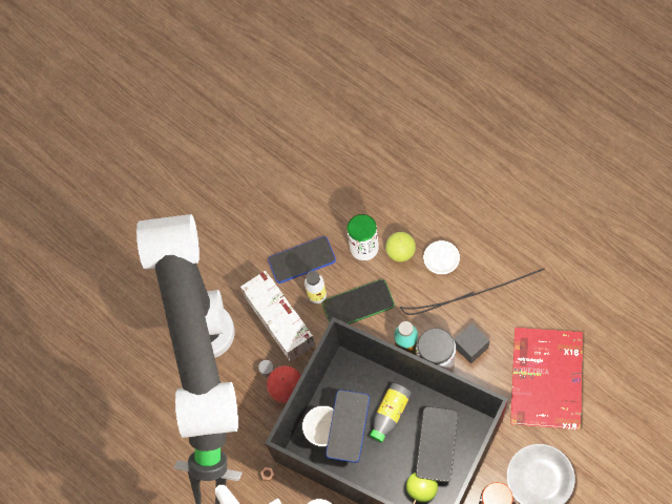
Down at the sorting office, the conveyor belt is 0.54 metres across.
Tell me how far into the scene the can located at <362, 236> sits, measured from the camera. About 2.59 metres
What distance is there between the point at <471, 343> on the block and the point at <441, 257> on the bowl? About 0.24 metres
